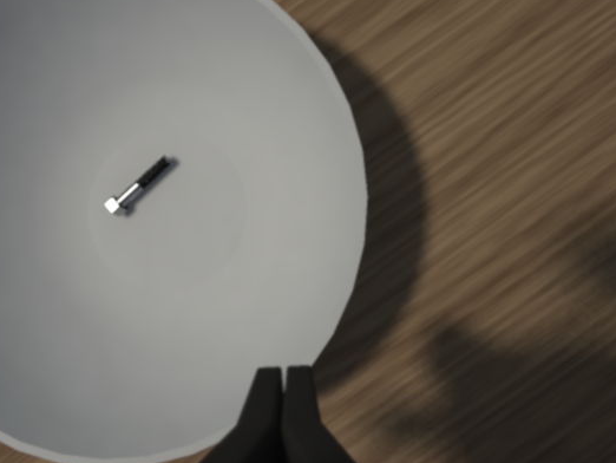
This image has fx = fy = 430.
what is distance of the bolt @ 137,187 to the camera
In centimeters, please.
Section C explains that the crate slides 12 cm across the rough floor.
18.6 cm.
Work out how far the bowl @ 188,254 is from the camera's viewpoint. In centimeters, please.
Looks like 19 cm.
